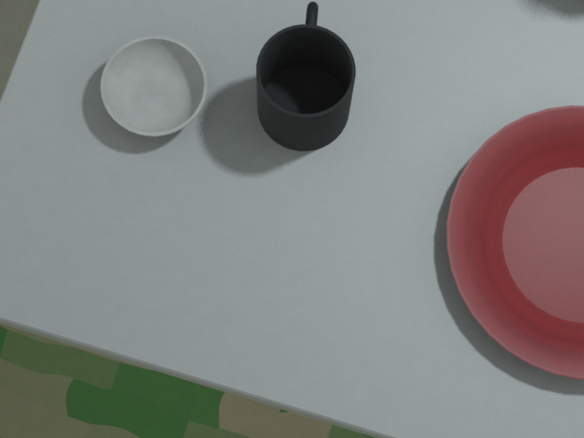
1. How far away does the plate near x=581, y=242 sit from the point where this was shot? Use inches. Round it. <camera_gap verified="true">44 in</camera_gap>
Depth: 44 in.
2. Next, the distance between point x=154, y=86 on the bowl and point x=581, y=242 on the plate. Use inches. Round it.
Straight line: 16 in.
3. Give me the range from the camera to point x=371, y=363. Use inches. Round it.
43 in from the camera.
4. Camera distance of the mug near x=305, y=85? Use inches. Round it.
It's 45 in away.
